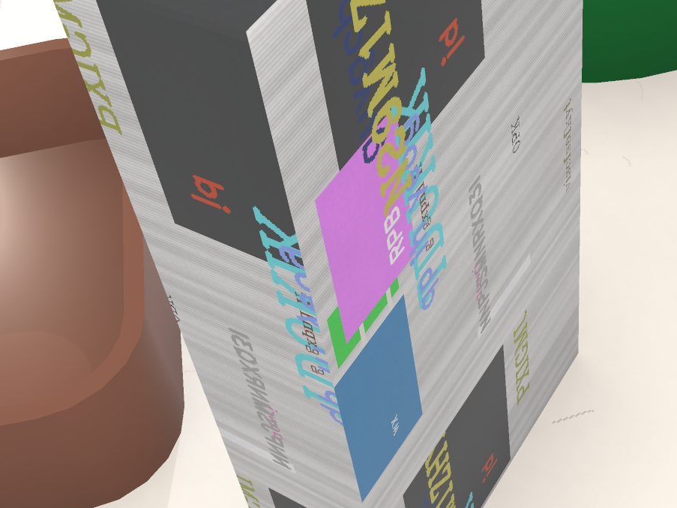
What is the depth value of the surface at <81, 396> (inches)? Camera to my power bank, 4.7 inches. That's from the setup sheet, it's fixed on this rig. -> 10.7 inches.
